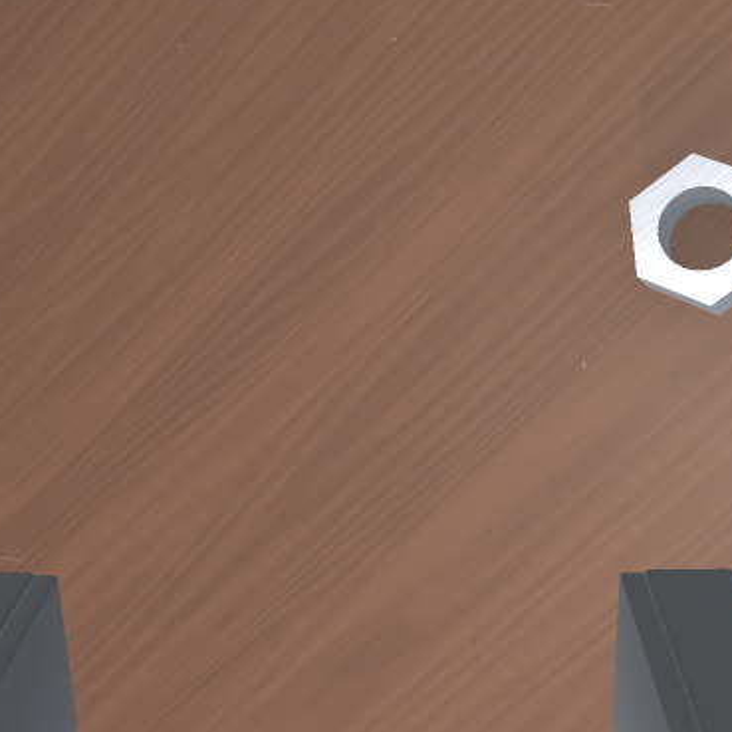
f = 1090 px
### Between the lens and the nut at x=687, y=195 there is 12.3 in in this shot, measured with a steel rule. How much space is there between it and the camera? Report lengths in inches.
12.3 in

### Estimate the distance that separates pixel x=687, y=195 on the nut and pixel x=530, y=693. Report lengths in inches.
approx. 6.1 in

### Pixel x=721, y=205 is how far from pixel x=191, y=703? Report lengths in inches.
approx. 9.4 in

